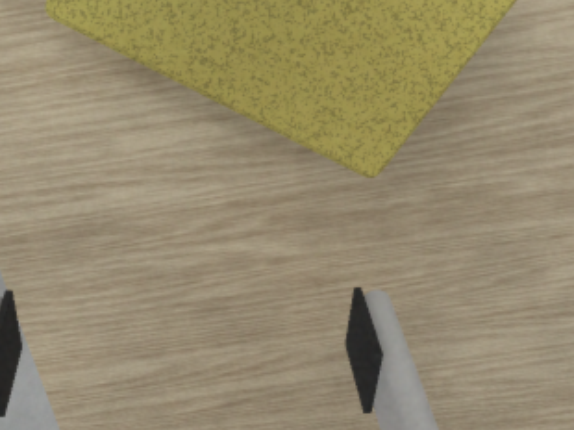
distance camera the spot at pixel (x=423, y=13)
18.8 centimetres
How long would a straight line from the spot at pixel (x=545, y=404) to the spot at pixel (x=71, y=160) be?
22.9 centimetres
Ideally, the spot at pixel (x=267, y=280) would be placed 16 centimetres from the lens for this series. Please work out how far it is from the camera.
27.4 centimetres
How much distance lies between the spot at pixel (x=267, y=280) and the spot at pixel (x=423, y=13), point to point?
12.1 centimetres
